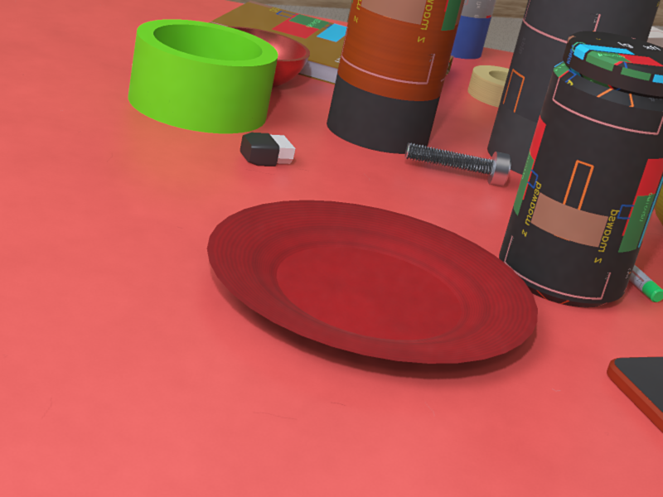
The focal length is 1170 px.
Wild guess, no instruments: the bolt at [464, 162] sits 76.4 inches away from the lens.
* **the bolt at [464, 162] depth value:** 31.4 inches.
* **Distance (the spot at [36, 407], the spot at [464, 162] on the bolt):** 16.1 inches.
